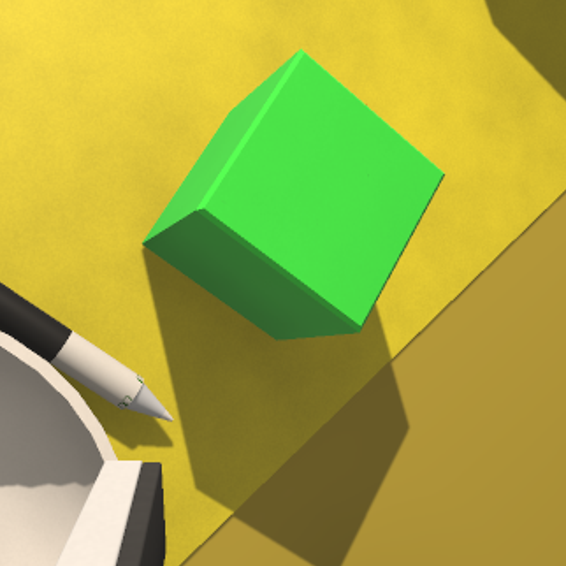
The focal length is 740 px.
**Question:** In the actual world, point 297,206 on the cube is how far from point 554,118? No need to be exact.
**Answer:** 15 centimetres.

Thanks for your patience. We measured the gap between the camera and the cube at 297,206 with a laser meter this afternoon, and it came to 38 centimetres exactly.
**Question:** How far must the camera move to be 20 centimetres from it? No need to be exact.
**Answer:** 18 centimetres.

